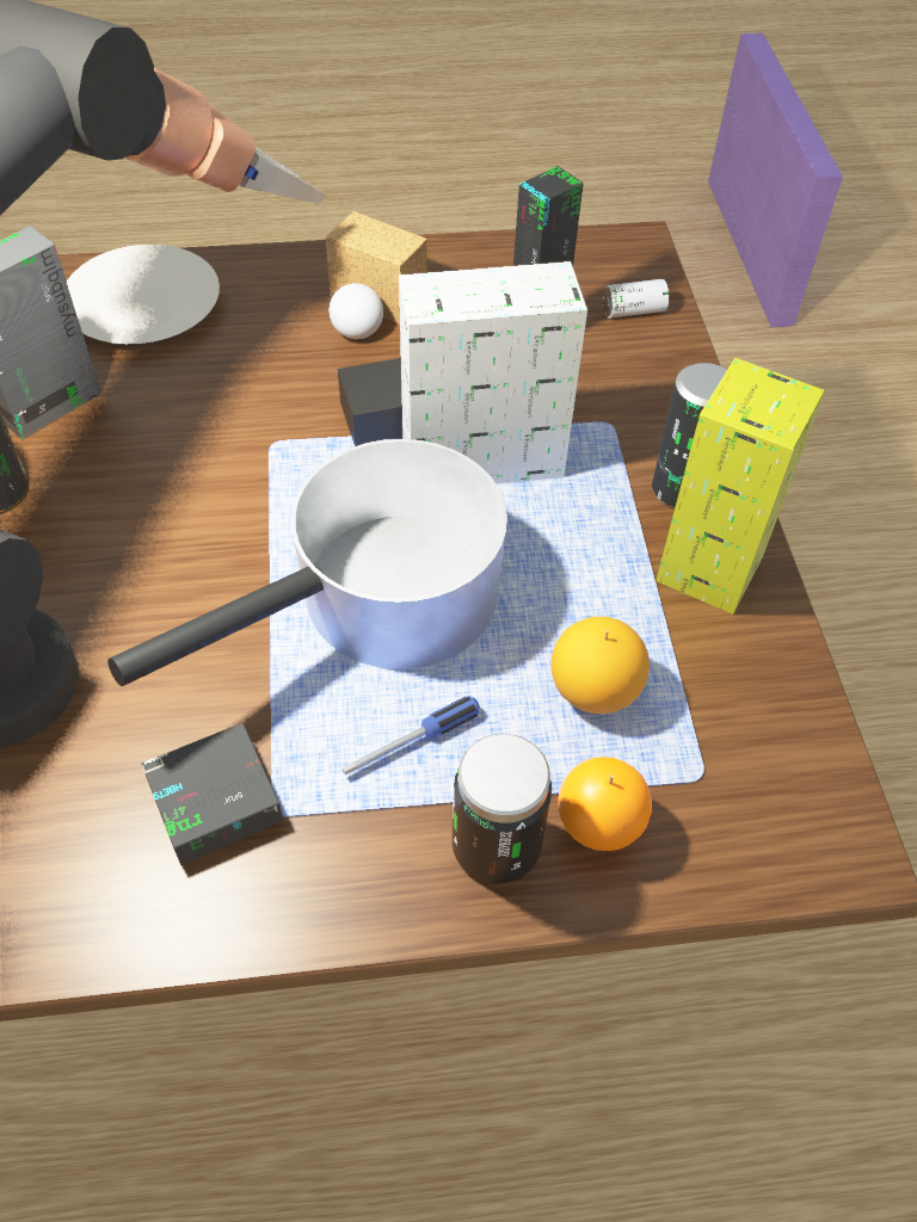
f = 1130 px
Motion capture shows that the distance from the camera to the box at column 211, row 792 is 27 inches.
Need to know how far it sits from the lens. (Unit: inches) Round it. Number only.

27

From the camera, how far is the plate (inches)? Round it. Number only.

39

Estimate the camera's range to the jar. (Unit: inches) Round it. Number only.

24

